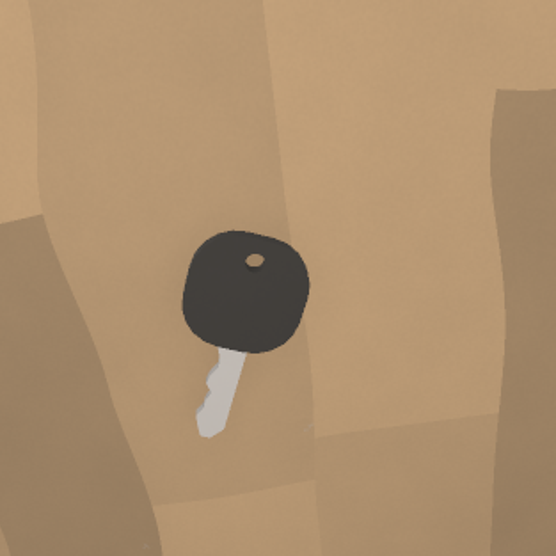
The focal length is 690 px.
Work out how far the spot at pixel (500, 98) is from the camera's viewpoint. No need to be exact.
Around 13 cm.
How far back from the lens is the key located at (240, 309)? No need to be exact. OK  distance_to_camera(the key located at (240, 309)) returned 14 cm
14 cm.
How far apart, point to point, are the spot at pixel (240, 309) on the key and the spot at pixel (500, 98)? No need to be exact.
Around 6 cm.
